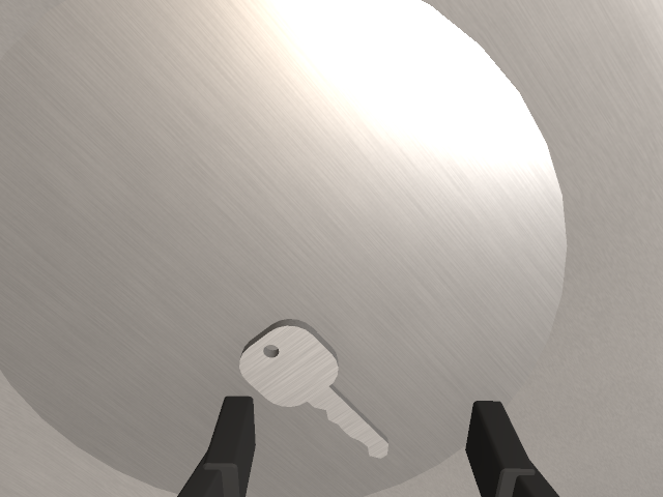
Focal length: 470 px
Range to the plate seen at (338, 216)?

110 millimetres or so.

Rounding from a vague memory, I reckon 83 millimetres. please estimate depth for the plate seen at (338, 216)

It's 110 millimetres away.

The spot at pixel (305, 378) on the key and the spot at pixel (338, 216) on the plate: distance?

45 millimetres

